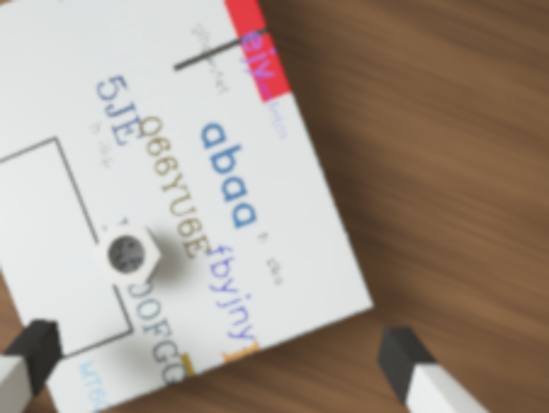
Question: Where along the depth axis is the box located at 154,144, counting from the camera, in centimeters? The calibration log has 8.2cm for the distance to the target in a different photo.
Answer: 15.5

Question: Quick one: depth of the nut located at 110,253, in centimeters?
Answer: 14

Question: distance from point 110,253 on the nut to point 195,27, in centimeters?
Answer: 8.2

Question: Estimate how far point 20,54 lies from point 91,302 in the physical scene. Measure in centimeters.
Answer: 8.9

